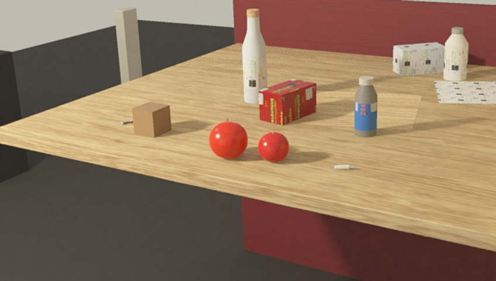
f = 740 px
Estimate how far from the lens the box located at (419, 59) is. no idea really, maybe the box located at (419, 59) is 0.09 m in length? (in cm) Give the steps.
Actual size ~ 14.1 cm
Endpoints: (393, 61), (444, 57)
Size in the image = sqrt((444 - 393)**2 + (61 - 57)**2) = 51 px
Depth = focal length * actual size / size in the image = 740 * 14.1 / 51 = 204.6 cm
